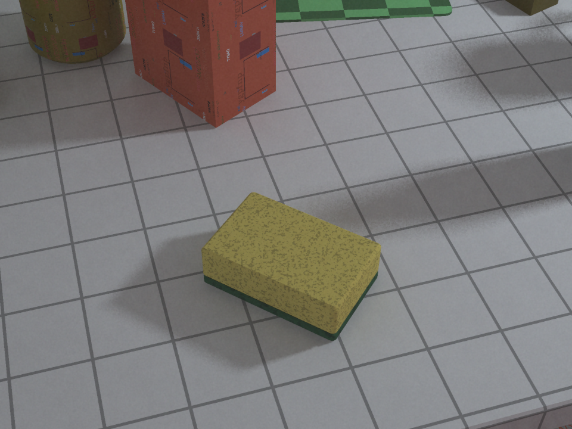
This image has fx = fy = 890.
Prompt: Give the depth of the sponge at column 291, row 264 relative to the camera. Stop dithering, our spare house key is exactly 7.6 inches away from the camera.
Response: I'd estimate 20.7 inches.

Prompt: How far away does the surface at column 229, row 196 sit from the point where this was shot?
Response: Somewhere near 24.1 inches.

